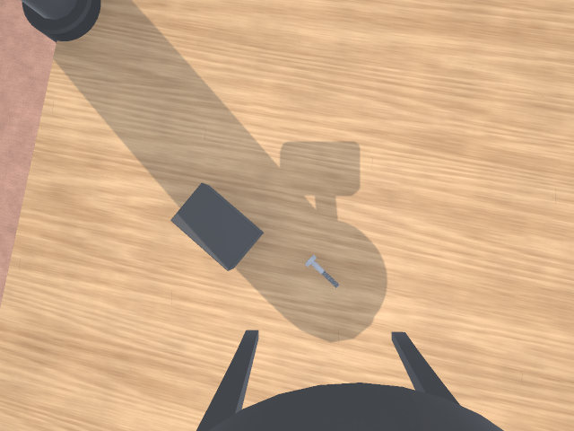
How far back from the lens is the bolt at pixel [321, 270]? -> 405 mm
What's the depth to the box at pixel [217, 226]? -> 398 mm
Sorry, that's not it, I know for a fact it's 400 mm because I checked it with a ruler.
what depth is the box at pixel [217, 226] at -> 400 mm
